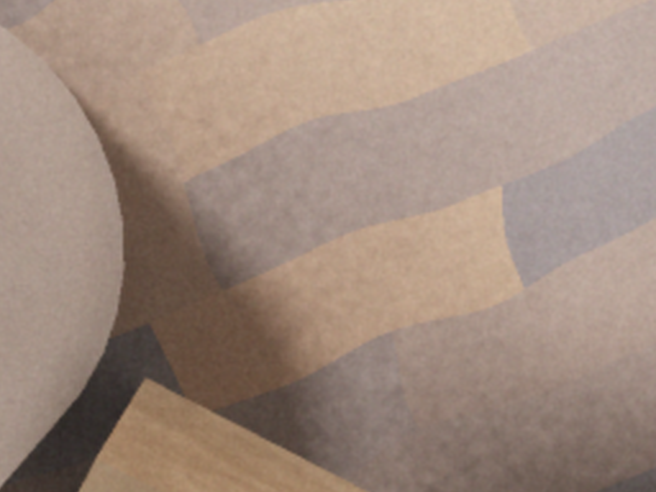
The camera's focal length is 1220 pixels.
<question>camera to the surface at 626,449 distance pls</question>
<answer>0.18 m or so.</answer>
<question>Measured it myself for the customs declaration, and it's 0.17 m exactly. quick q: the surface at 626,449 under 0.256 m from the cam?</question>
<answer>Yes.</answer>
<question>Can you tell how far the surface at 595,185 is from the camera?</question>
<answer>Depth: 0.168 m.</answer>
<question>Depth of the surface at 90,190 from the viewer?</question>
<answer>That's 0.141 m.</answer>
